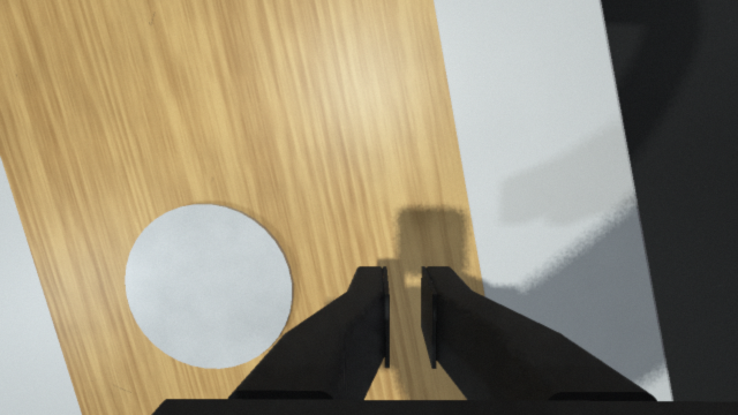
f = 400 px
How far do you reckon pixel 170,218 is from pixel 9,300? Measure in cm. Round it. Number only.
12
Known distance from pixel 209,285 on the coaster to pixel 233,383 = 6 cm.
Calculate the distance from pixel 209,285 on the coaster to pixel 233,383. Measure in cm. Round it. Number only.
6
